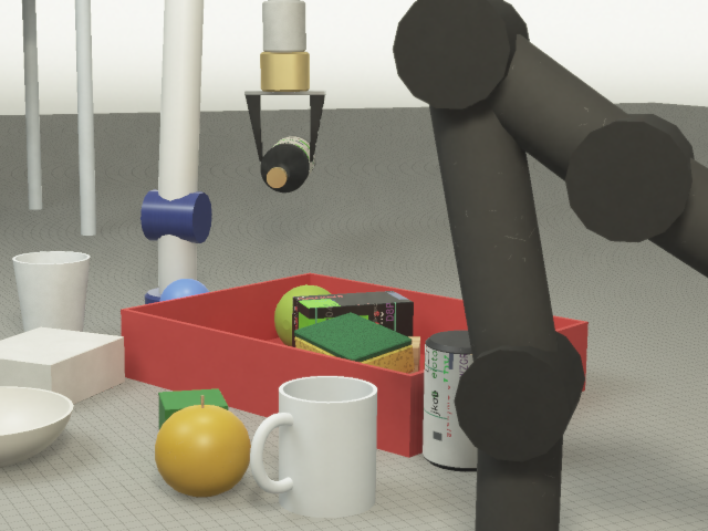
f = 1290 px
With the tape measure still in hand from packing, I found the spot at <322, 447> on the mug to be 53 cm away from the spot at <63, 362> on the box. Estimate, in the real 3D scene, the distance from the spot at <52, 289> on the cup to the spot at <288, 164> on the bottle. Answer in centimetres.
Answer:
I get 83.4 cm.
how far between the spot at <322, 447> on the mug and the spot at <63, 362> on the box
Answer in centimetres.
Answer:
I get 53 cm.
